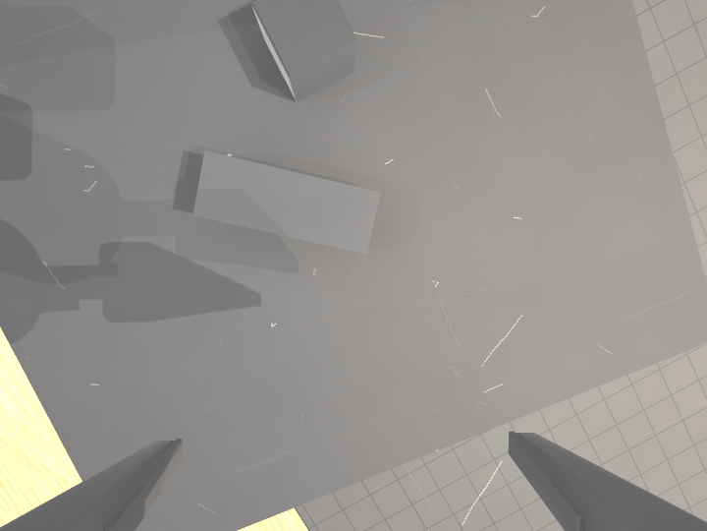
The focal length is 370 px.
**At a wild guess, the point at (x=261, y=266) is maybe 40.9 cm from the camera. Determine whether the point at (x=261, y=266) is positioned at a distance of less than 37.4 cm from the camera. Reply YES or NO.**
YES

